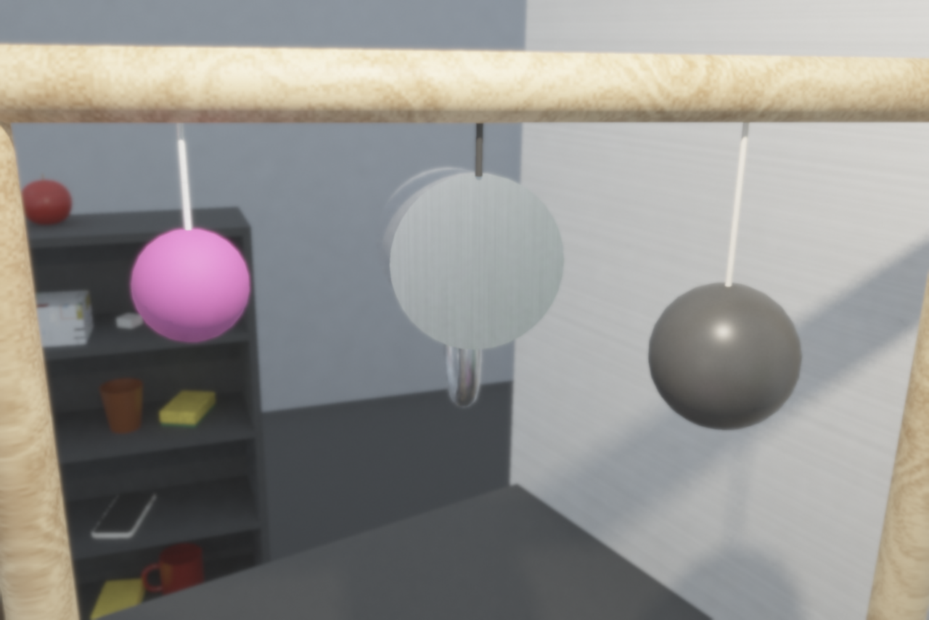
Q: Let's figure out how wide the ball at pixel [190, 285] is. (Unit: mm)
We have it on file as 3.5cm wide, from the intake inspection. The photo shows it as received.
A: 35 millimeters
